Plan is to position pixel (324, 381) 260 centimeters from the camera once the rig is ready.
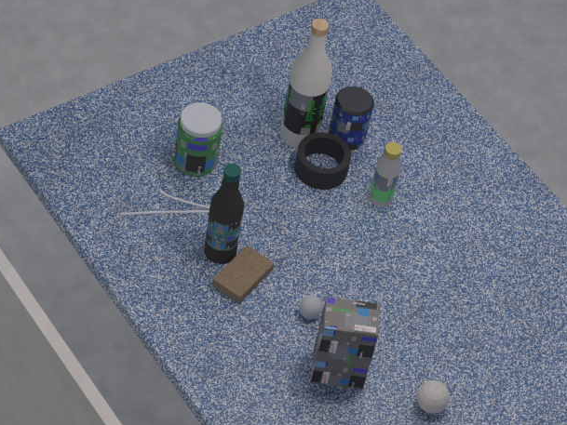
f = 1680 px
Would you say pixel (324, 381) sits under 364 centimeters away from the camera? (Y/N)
Y.
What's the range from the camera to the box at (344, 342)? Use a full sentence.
The z-distance from the camera to the box at (344, 342) is 280 centimeters.
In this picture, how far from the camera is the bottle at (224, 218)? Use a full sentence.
Relative to the camera, the bottle at (224, 218) sits at a depth of 294 centimeters.
